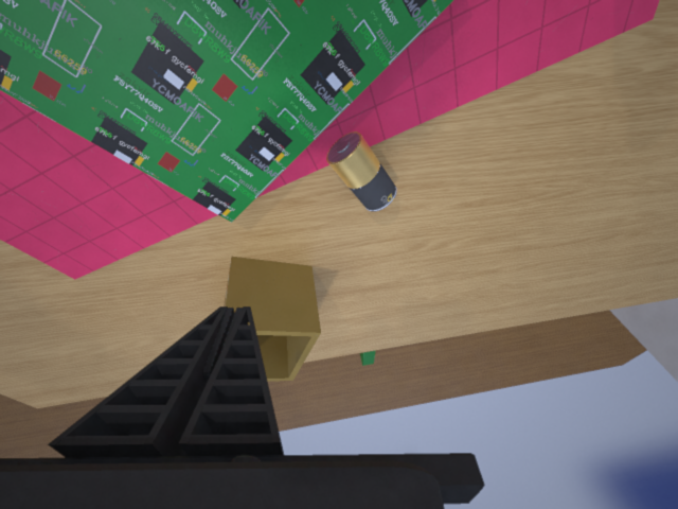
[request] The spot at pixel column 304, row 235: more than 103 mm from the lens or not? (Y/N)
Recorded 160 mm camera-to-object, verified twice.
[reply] Y.
